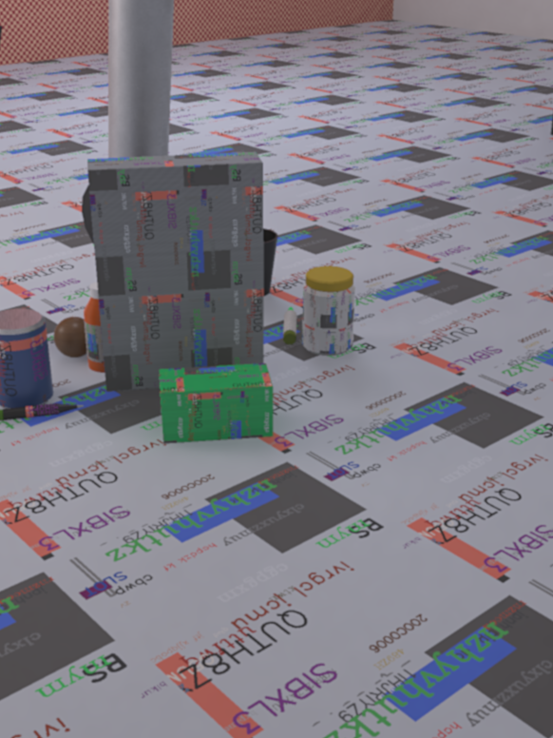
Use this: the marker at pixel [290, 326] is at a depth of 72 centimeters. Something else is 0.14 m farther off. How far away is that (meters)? Going by the figure you gave, it's 0.86 m.
